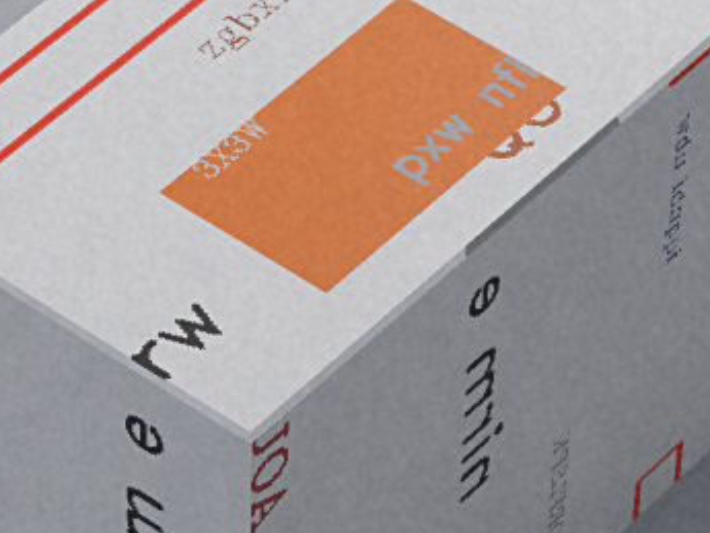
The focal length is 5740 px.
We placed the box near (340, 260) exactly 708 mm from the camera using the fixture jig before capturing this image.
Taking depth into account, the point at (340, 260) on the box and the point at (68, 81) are 47 mm apart.
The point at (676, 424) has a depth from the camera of 788 mm.
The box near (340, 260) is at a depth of 708 mm.
